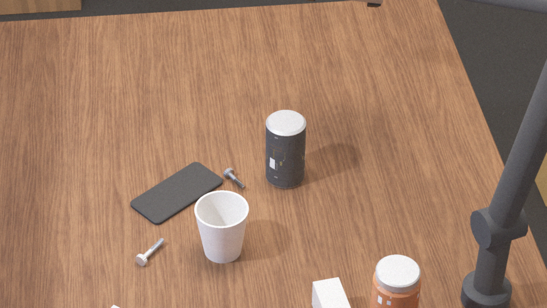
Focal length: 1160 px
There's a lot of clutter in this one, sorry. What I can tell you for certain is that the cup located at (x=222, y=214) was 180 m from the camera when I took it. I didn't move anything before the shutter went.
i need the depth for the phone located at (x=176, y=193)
193 centimeters
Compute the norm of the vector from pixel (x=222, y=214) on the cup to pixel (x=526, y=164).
53 centimeters
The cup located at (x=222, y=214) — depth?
Roughly 183 centimeters. The 180 m figure must have the wrong number or unit.
